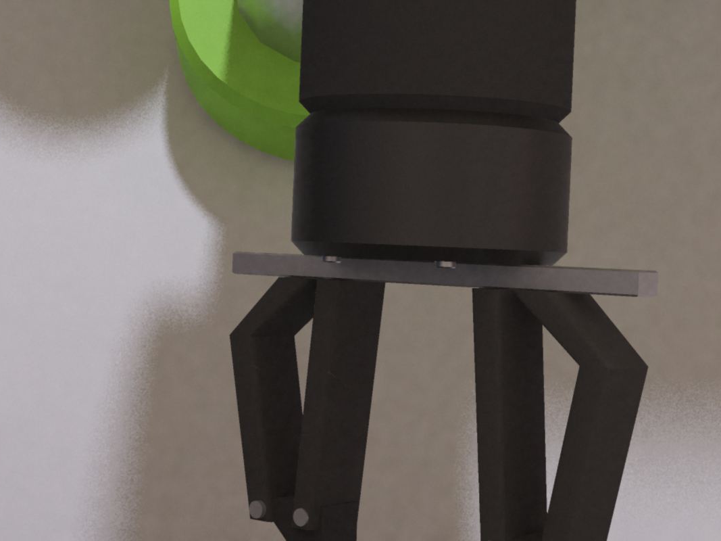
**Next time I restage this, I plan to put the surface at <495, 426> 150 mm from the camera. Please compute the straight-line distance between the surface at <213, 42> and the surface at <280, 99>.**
approximately 39 mm

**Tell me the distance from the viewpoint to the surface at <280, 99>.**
approximately 658 mm

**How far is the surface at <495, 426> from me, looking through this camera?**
approximately 382 mm

